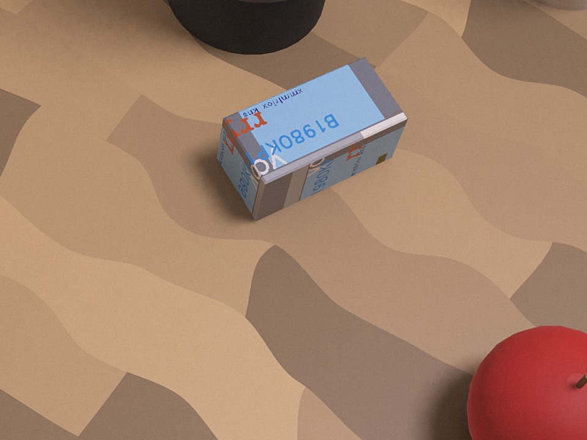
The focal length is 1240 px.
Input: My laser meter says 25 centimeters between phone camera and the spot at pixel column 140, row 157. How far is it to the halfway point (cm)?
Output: 12.5 centimeters
